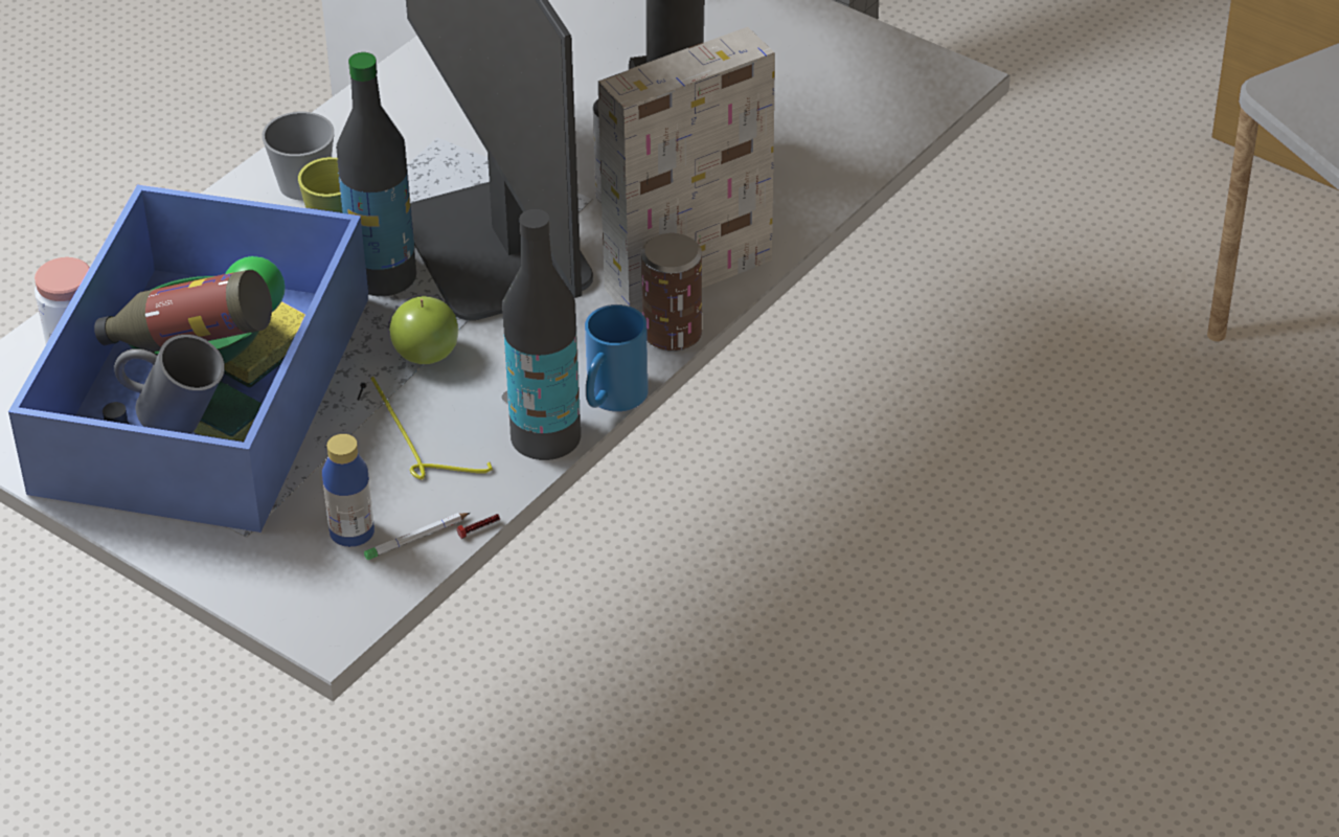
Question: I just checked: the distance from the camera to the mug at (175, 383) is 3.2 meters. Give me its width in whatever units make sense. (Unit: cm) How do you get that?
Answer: Distance from the camera = 320.0 cm (as stated)
Edges: (137, 399), (222, 373)
Size in pixels = √((222 − 137)² + (399 − 373)²) = 89 px
Focal length ≈ 3030 px
Actual size = distance from the camera × size in pixels ÷ focal length = 320.0 × 89 ÷ 3030 = 9.4 cm
